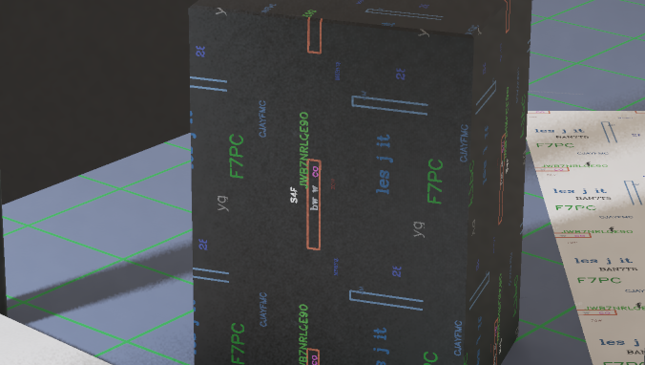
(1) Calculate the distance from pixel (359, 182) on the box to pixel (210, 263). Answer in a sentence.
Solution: A string stretched from pixel (359, 182) on the box to pixel (210, 263) would measure 56 millimetres.
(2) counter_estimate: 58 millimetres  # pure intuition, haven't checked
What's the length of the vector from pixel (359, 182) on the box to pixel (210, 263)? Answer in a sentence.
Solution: From pixel (359, 182) on the box to pixel (210, 263) it is 56 millimetres.
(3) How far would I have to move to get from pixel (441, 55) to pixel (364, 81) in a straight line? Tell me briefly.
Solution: Straight-line distance, pixel (441, 55) to pixel (364, 81): 25 millimetres.
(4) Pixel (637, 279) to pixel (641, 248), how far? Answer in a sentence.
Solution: The straight-line distance between pixel (637, 279) and pixel (641, 248) is 27 millimetres.
